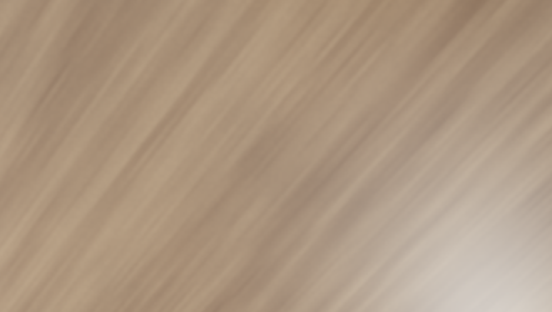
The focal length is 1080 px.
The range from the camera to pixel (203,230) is 7.7 inches.
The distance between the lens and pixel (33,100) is 7.3 inches.
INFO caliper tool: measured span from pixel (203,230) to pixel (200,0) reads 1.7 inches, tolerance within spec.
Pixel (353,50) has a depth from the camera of 6.6 inches.
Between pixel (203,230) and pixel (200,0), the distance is 1.7 inches.
